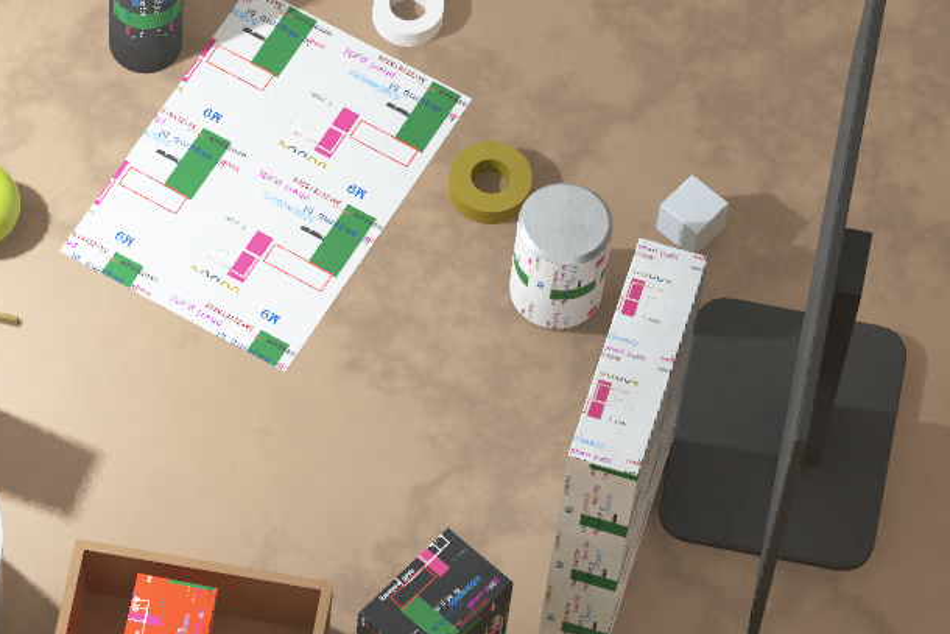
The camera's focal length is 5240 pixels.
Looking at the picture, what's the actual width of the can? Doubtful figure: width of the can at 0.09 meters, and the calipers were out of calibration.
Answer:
0.07 meters wide.
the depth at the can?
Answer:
The depth is 4.08 meters.
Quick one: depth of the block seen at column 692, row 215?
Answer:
It's 4.17 meters away.
